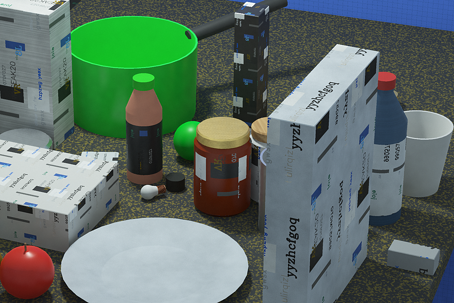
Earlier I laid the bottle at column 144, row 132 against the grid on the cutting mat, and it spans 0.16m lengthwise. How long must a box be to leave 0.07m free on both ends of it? It works out to 0.3m.
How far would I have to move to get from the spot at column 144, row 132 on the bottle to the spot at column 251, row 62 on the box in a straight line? Straight line: 0.22m.
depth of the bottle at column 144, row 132 Depth: 2.12m.
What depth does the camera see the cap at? The depth is 2.13m.
